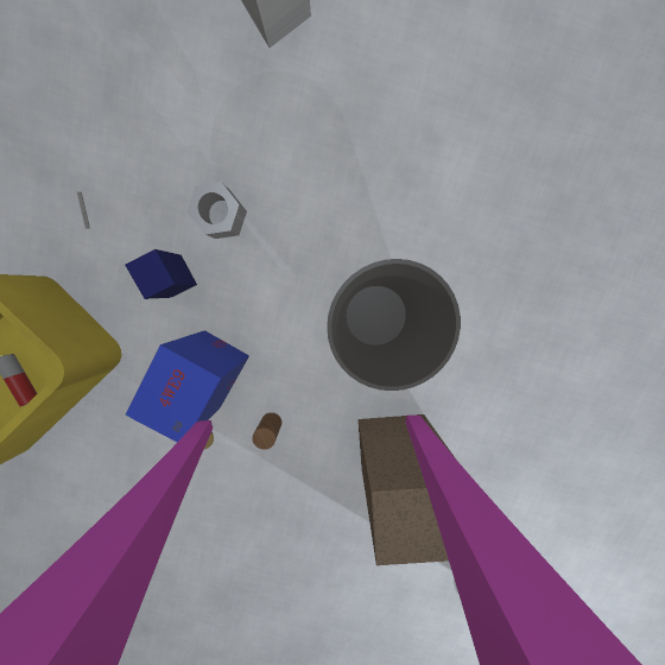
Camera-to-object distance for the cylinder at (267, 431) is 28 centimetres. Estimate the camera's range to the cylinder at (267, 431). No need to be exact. 28 centimetres
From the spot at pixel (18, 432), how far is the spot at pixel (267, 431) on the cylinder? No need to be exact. 24 centimetres
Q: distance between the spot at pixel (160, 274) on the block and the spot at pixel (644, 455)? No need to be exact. 58 centimetres
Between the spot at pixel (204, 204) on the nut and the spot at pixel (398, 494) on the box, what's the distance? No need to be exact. 32 centimetres
